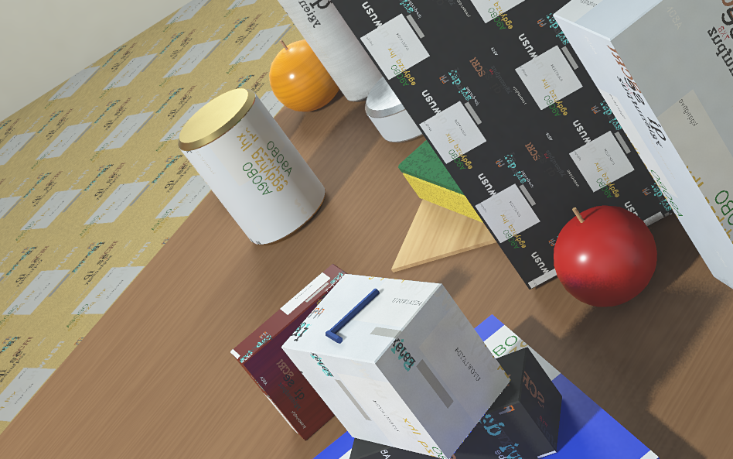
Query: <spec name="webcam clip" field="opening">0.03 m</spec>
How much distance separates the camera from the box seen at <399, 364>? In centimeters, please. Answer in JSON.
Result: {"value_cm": 81.3}
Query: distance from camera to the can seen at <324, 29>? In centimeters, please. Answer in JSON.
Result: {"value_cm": 138.9}
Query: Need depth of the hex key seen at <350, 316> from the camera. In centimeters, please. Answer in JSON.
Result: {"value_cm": 84.8}
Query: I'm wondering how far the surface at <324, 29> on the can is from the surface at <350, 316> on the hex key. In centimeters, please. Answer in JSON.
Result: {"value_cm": 58.3}
